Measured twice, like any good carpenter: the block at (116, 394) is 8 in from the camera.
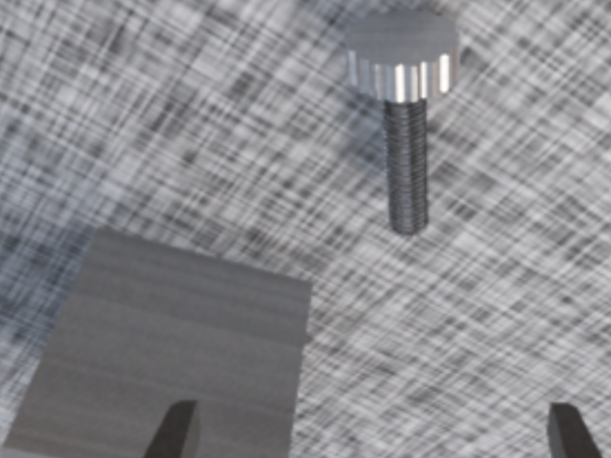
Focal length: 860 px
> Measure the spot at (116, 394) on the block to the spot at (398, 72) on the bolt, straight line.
Approx. 3.9 in.
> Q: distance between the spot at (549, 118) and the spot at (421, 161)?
Approx. 1.3 in.
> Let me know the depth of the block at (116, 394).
8 in.
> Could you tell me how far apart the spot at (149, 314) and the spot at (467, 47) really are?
Approx. 4 in.
